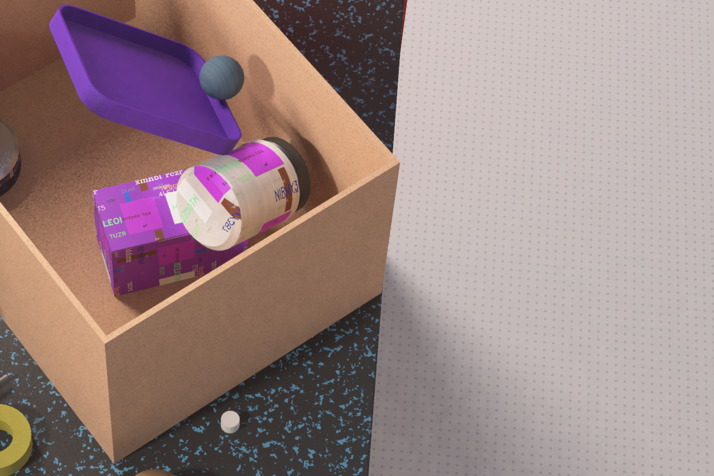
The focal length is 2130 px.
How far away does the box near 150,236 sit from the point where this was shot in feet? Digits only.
6.3

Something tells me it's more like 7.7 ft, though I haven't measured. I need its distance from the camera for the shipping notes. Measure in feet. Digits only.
6.3

